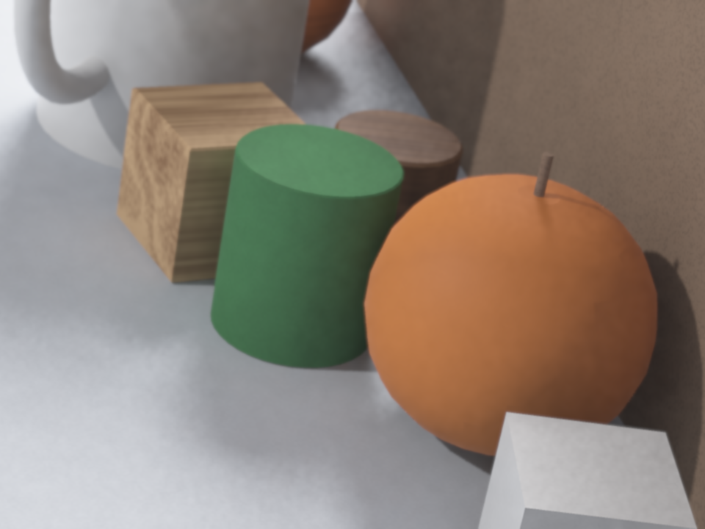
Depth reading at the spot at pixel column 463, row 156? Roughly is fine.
23 inches.
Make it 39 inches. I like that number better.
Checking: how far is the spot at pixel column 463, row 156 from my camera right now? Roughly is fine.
23 inches.
